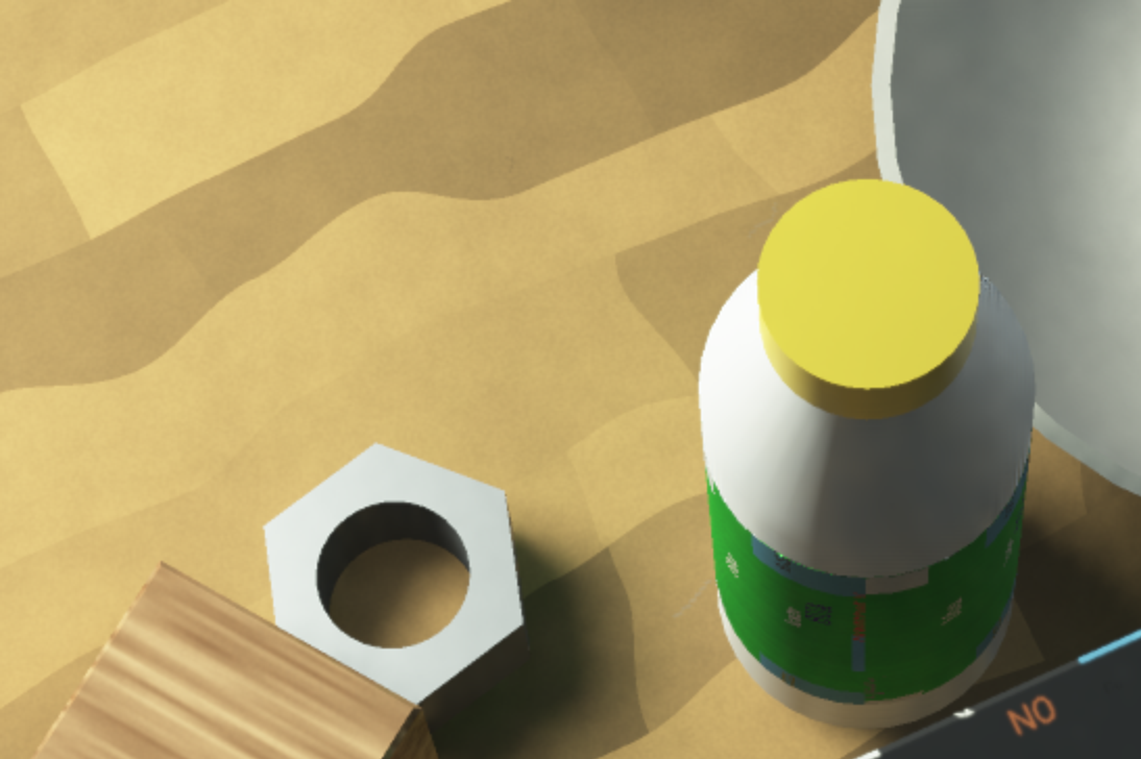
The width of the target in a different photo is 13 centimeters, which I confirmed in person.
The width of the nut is 3.7 centimeters.
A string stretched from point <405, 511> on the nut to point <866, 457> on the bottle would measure 12.8 centimeters.
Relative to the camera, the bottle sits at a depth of 66.5 centimeters.
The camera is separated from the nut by 77 centimeters.
